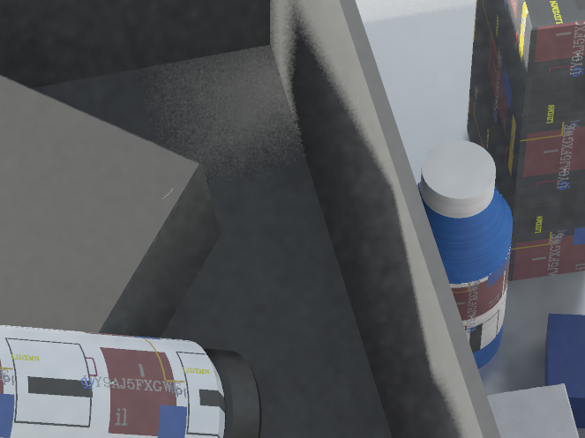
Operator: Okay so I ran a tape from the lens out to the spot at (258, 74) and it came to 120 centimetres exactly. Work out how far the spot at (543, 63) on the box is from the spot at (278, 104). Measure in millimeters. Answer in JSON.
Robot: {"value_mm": 163}
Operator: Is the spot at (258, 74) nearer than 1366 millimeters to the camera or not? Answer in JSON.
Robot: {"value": true}
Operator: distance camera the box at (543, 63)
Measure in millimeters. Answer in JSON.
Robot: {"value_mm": 1053}
